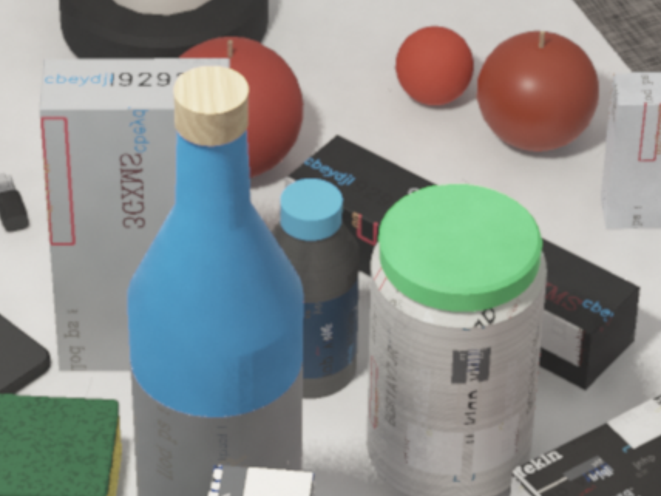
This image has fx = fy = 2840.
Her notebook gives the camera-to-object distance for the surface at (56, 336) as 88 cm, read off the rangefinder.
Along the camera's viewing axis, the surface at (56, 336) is 88 cm out.
